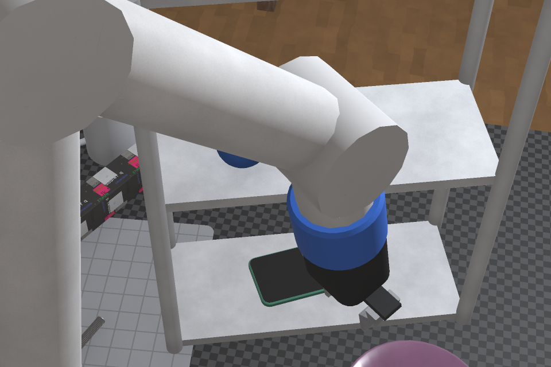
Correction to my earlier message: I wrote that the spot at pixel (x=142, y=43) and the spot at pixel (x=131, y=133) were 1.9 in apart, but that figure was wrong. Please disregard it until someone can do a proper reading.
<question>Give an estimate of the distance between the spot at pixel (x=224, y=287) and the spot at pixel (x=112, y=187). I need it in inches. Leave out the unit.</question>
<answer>8.5</answer>
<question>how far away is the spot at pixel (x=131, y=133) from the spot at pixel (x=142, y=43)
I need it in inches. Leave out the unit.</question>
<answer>34.9</answer>
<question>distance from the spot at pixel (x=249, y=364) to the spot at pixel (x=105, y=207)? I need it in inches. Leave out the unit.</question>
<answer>12.1</answer>
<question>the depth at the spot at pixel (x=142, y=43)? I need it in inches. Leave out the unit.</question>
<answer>16.8</answer>
